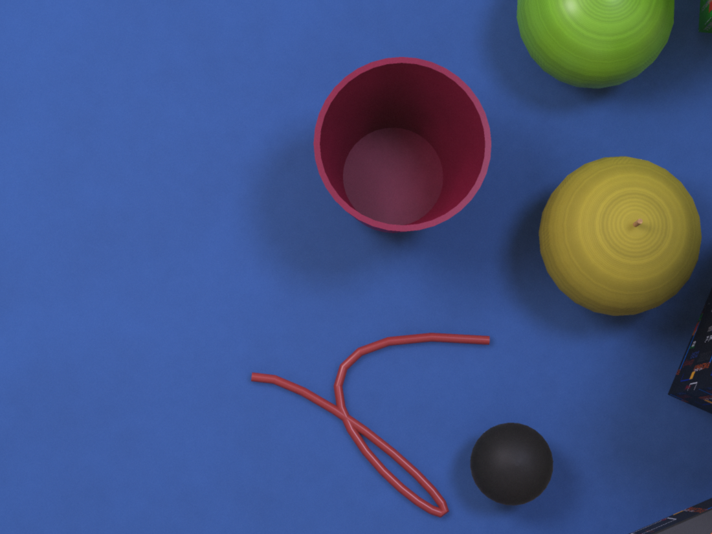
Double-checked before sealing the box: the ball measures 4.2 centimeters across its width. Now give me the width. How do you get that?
True size ≈ 4.2 cm (your figure)
No estimate is needed, so the answer is 4.2 cm.
